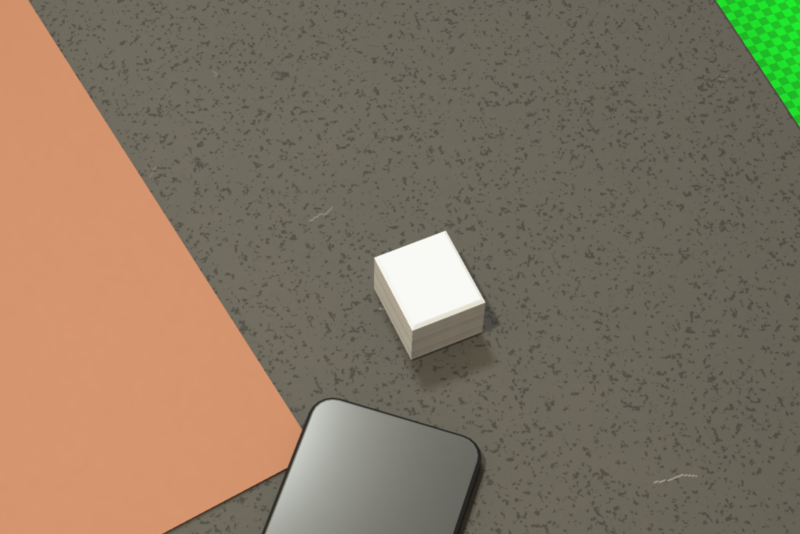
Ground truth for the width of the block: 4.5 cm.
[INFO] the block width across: 4.5 cm
